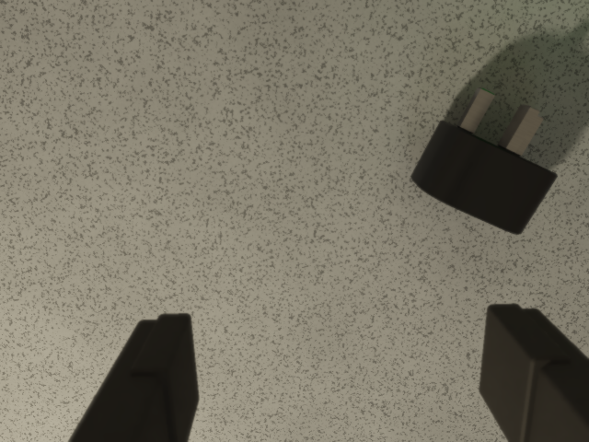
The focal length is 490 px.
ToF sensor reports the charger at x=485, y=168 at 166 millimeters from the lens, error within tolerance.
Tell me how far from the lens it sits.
166 millimeters

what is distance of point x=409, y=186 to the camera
Around 203 millimeters

